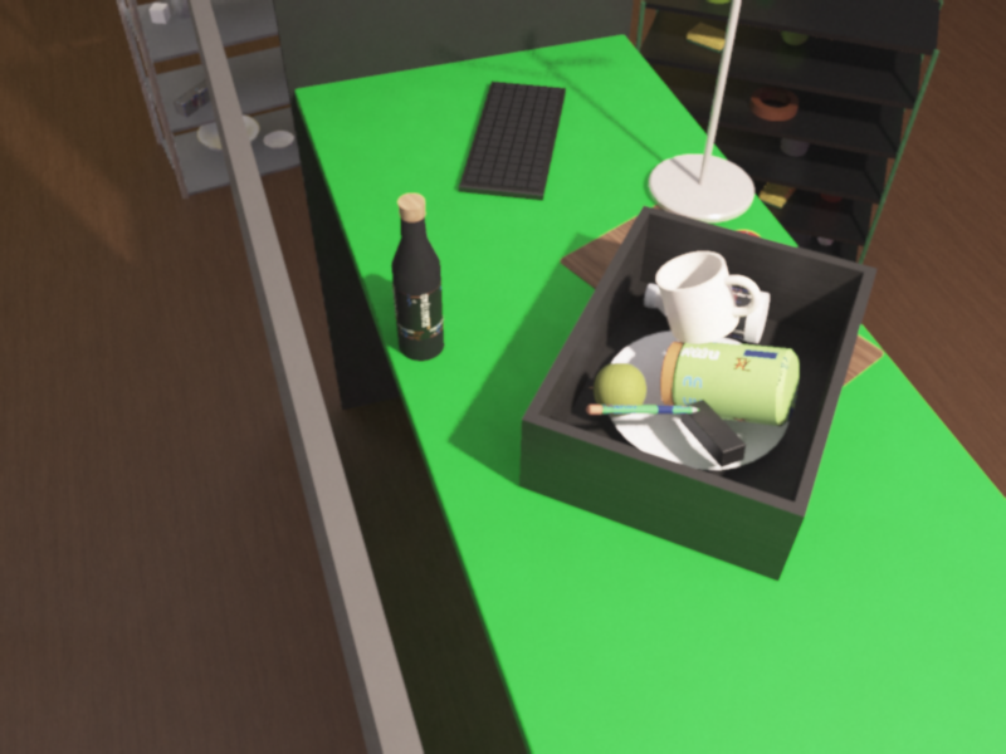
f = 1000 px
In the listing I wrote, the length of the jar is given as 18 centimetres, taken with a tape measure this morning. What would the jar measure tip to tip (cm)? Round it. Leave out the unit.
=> 18
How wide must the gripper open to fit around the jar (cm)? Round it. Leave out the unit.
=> 10
